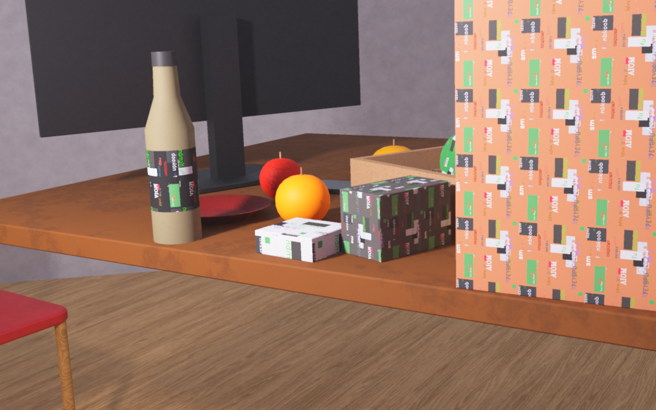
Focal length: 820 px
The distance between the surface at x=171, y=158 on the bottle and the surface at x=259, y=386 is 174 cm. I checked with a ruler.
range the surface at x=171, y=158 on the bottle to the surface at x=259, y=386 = 174 cm
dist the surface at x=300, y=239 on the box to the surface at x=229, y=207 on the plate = 30 cm
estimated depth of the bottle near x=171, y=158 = 99 cm
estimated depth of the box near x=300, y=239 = 91 cm
